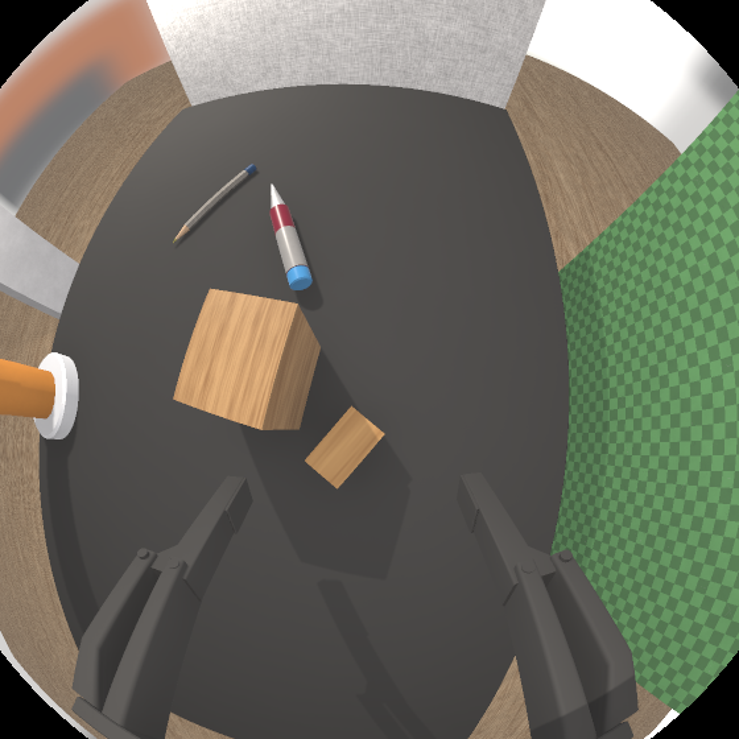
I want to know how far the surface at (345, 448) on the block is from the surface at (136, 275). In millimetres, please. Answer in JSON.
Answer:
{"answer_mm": 254}
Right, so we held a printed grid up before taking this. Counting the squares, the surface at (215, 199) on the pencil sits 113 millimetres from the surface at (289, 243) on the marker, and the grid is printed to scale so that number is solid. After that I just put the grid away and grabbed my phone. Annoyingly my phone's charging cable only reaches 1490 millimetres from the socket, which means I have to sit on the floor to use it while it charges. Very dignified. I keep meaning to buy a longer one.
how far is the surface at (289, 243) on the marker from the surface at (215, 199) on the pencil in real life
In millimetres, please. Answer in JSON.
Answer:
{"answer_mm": 113}
